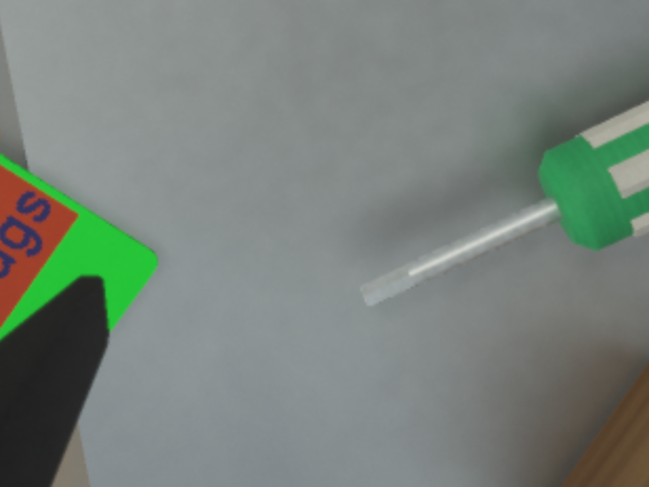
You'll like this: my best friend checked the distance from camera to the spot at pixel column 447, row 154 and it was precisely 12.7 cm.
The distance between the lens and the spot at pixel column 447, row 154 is 12.7 cm.
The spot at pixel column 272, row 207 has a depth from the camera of 12.9 cm.
